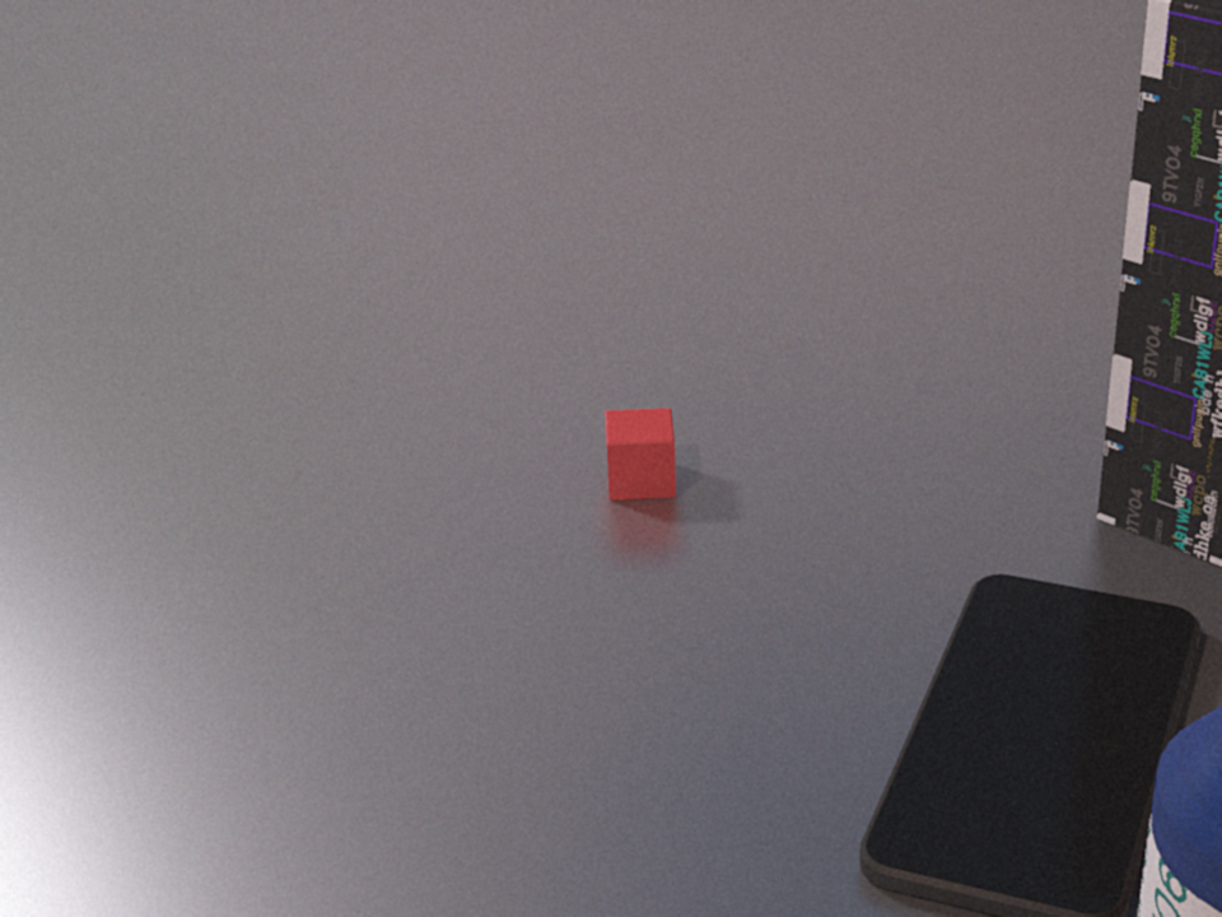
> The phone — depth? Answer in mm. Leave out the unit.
618
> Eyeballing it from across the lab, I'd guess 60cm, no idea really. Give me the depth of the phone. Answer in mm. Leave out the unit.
618
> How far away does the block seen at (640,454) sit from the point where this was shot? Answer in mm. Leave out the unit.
752
